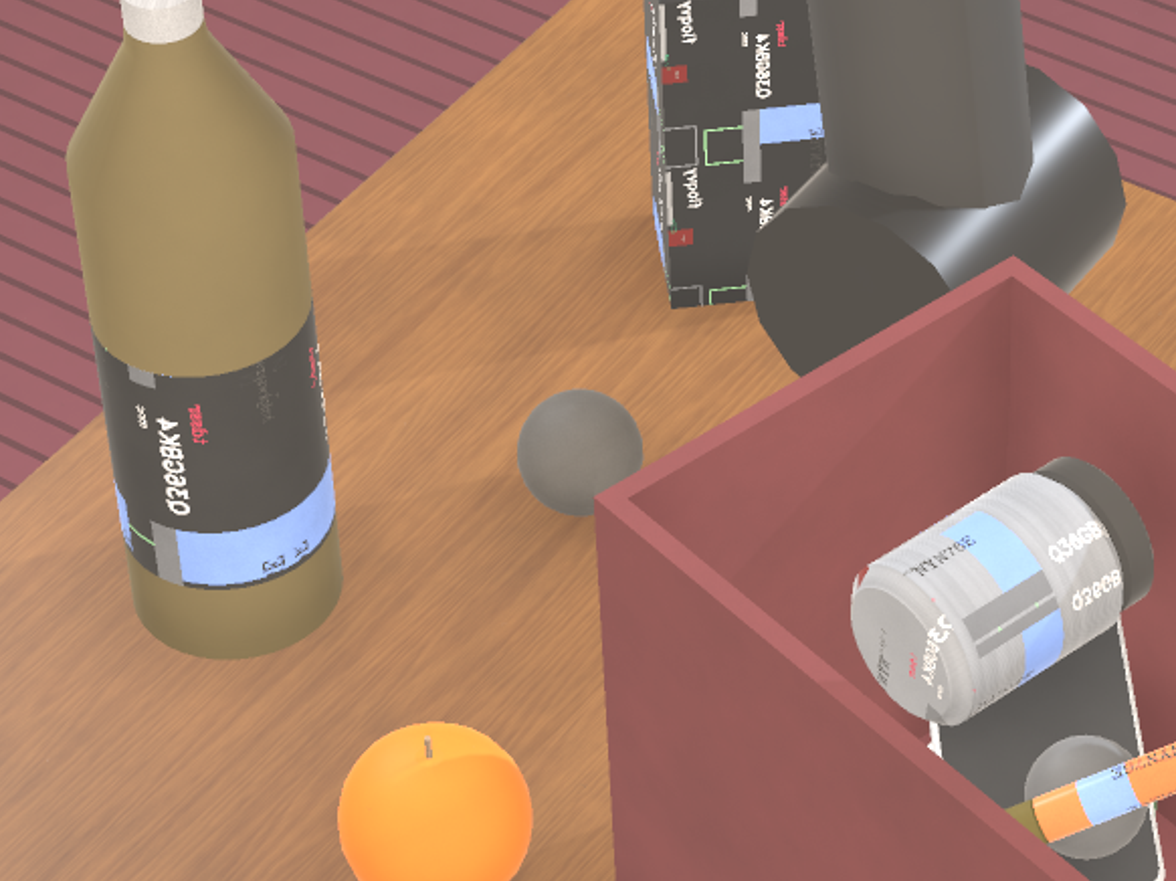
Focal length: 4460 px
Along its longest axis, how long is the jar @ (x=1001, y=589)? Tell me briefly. 0.11 meters, roughly.
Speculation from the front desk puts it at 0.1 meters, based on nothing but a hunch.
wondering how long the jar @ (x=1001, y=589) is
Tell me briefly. Roughly 0.11 meters at its longest.
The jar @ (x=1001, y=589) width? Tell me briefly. roughly 0.06 meters
